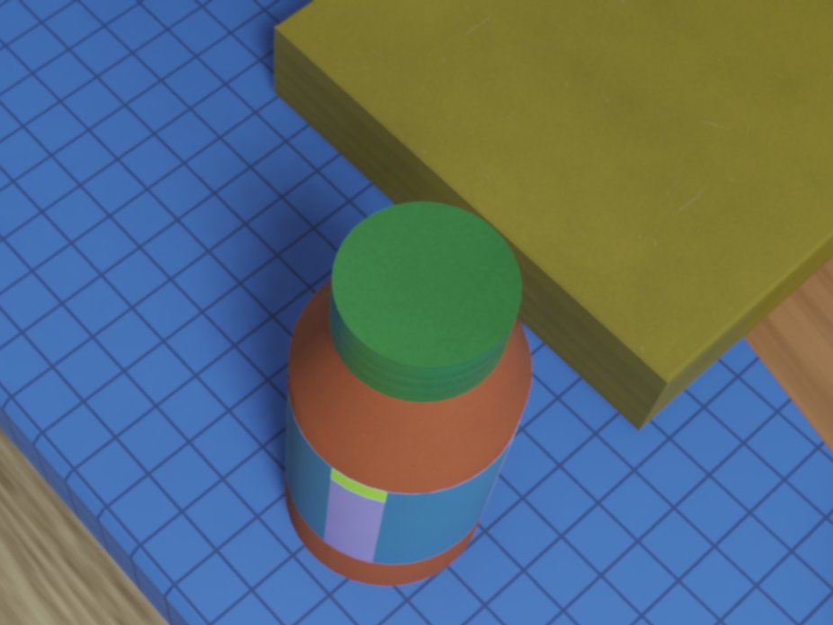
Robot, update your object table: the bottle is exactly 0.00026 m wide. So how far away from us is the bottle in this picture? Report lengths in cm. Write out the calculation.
0.00026 m can't be right, so I'll go by the picture.
True size ≈ 4.1 cm
Endpoints: (290, 348), (513, 437)
Apparent size = sqrt((513 - 290)^2 + (437 - 348)^2) = 240 px
Focal length ≈ 1390 px
Distance = focal length * true size / apparent size = 1390 * 4.1 / 240 = 23.7 cm
